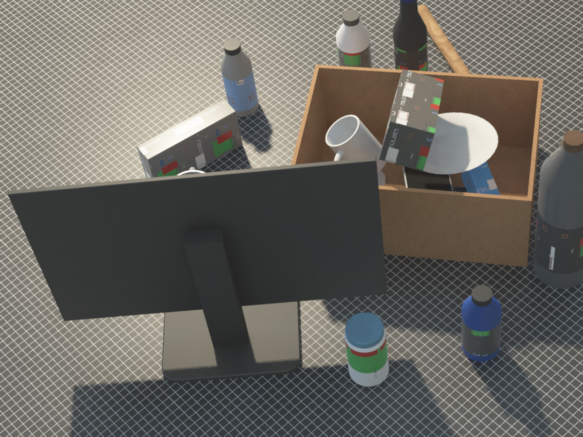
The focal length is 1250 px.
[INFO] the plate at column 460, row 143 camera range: 2.06 meters.
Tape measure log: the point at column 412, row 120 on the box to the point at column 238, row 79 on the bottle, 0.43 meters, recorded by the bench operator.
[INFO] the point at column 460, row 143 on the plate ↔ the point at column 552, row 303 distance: 0.3 meters.
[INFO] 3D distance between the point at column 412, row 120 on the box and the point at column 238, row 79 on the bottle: 0.43 meters.
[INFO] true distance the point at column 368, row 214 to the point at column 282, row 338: 0.31 meters.
